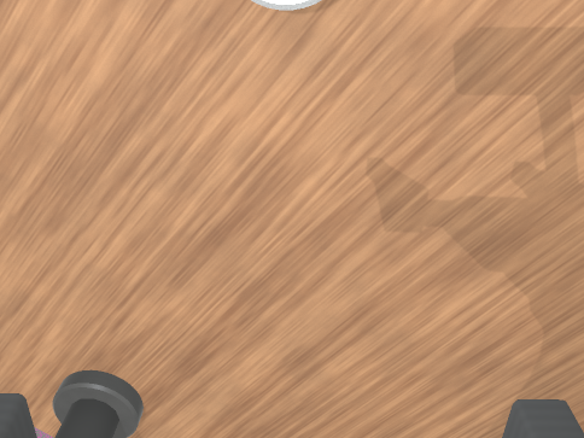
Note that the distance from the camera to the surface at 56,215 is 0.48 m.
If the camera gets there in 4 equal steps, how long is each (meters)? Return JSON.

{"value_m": 0.12}

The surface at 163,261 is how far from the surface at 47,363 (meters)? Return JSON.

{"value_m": 0.194}

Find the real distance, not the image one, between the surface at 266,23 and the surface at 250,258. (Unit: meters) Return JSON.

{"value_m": 0.195}

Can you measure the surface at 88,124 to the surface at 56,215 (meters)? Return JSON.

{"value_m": 0.094}

